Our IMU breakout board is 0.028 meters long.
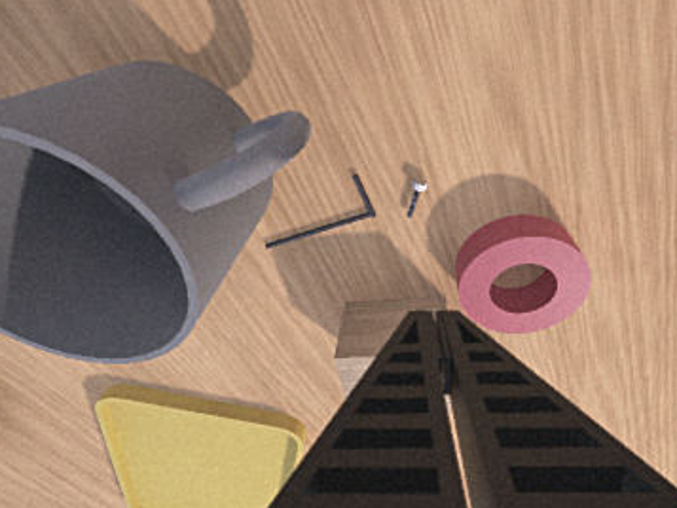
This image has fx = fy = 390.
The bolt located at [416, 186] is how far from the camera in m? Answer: 0.168 meters
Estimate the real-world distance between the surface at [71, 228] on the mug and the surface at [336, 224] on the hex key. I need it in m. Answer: 0.115 meters
